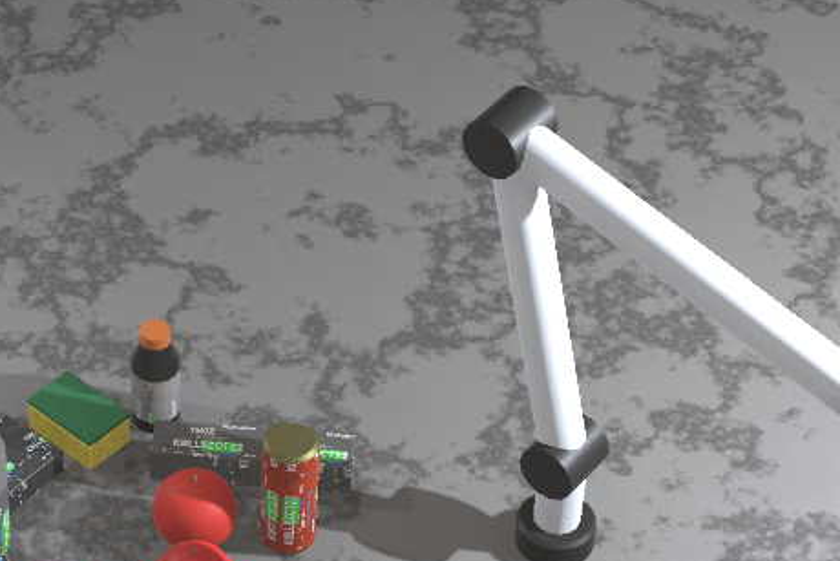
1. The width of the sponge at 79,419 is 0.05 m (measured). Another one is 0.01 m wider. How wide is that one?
0.06 m
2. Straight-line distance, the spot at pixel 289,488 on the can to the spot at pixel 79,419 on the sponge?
~0.19 m
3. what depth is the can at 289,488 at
~2.27 m
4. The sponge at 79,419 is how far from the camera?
~2.38 m
